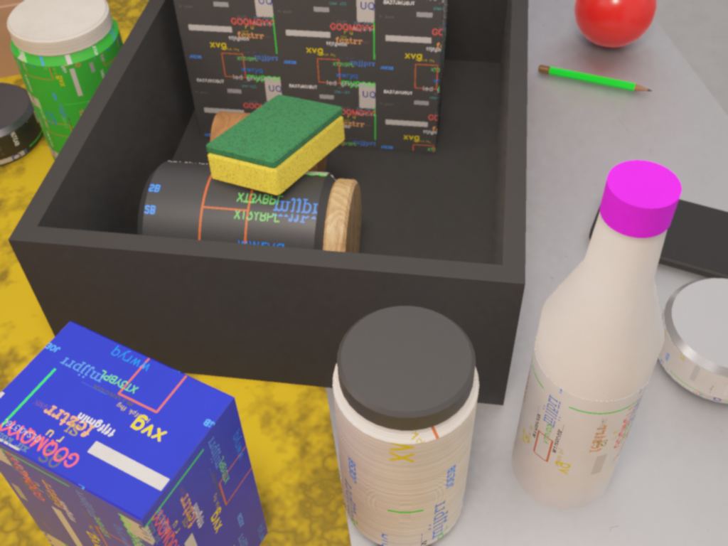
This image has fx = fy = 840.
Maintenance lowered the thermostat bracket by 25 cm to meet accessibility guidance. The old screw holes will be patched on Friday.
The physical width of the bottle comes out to 6 cm.
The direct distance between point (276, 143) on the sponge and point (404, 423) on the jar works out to 23 cm.
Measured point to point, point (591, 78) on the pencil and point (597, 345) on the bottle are 46 cm apart.
